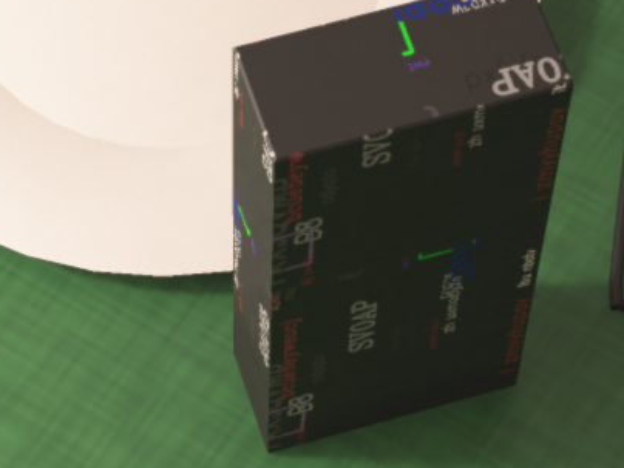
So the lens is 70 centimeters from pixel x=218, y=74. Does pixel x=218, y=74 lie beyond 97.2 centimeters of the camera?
No
